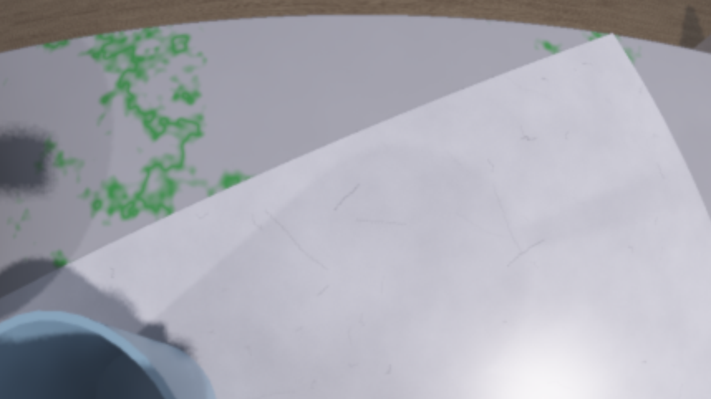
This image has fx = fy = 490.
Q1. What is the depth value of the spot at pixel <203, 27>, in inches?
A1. 9.7 inches.

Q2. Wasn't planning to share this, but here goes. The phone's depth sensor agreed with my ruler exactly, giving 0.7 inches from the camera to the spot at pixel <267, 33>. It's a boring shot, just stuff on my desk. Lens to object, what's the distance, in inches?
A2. I think there's been a mix-up: it looks like 9.7 inches, not 0.7 inches.

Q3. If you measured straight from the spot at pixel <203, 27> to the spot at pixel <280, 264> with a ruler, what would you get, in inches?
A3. Estimated: 5.4 inches.

